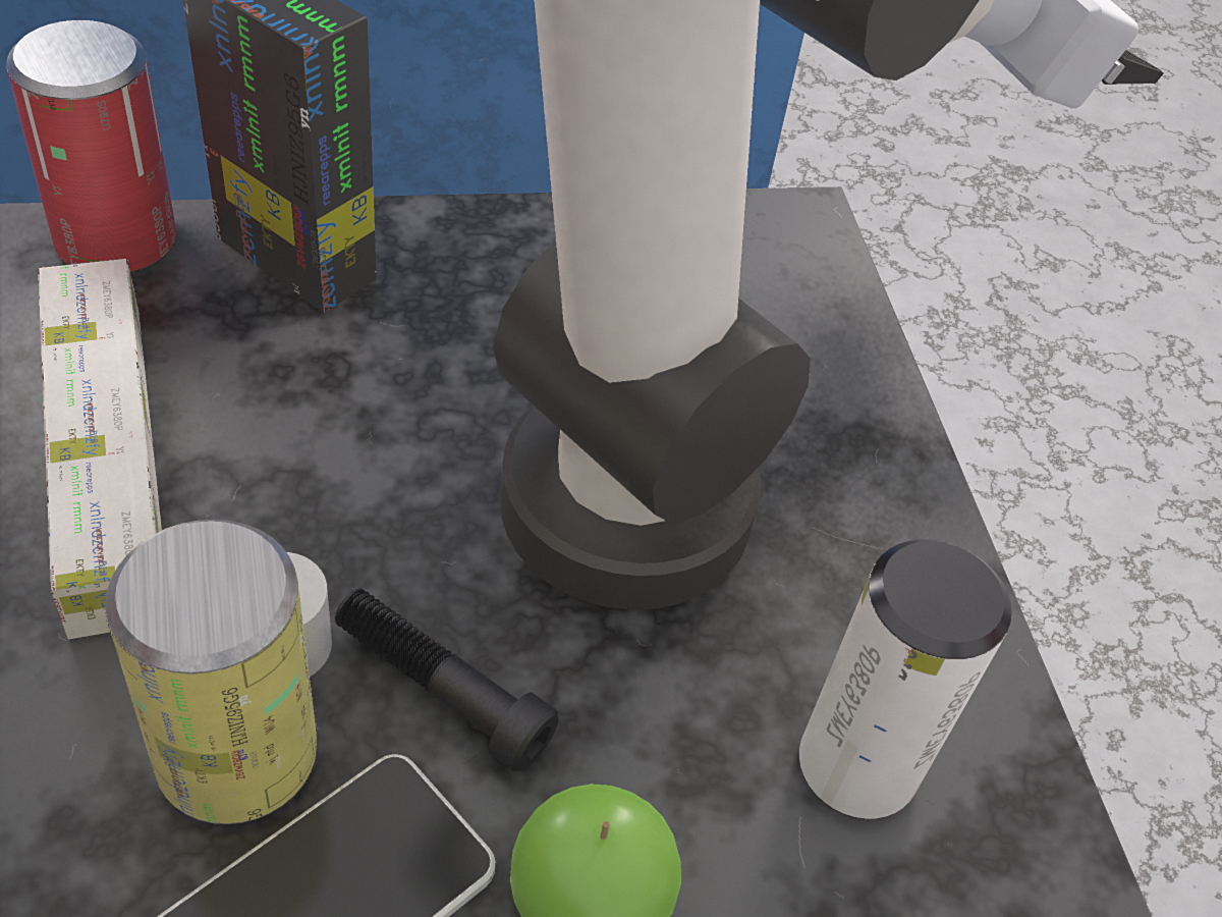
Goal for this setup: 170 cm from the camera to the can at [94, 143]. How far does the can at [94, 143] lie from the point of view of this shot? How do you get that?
Physical span ≈ 13.2 cm
Endpoints: (65, 21), (131, 272)
Apparent span = √((131 - 65)² + (272 - 21)²) = 260 px
Focal length ≈ 1370 px
Depth = focal length × physical span / apparent span = 1370 × 13.2 / 260 = 69.6 cm
